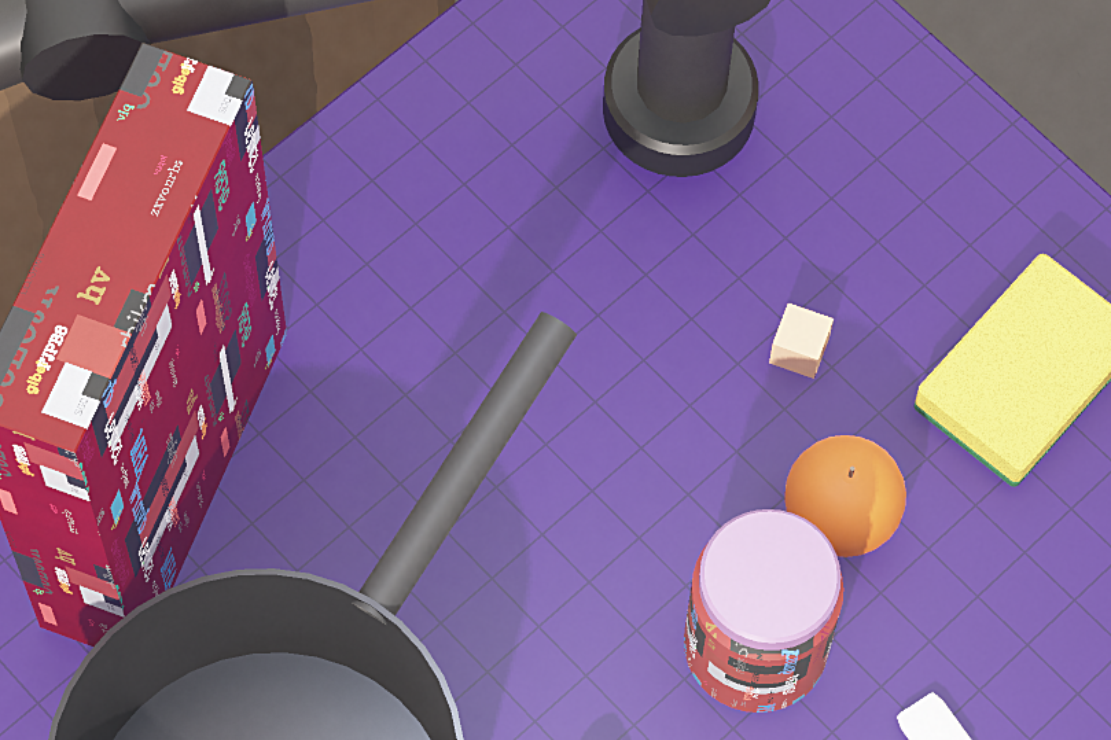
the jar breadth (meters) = 0.07
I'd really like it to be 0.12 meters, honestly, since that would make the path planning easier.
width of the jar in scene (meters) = 0.07
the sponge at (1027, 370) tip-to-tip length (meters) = 0.11
